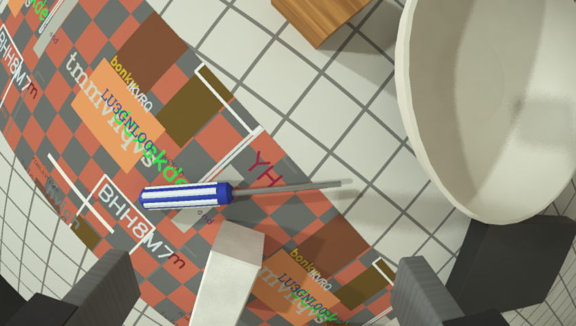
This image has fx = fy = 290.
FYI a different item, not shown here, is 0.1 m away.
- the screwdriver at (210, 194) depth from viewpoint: 0.193 m.
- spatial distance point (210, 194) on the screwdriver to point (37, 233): 0.222 m.
